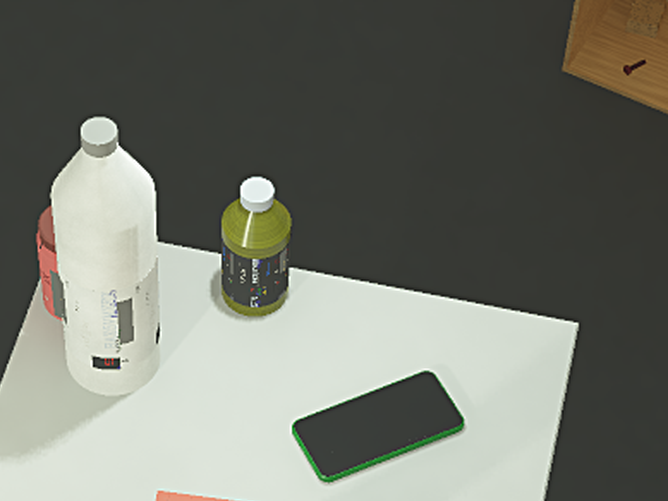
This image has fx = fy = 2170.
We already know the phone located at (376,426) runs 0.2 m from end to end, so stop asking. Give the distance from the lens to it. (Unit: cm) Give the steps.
True size ≈ 20.0 cm (from the question)
Endpoints: (306, 454), (448, 397)
Apparent size = √((448 - 306)² + (454 - 397)²) = 153 px
Distance = focal length · true size / apparent size = 2170 · 20.0 / 153 = 283.7 cm
